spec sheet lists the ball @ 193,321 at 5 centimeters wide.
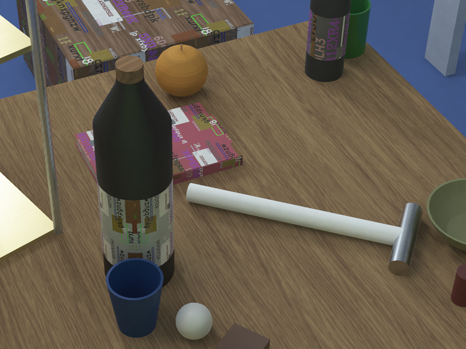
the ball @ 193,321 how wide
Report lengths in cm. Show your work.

Real span ≈ 5.0 cm (as stated)
No estimate is needed, so the answer is 5.0 cm.
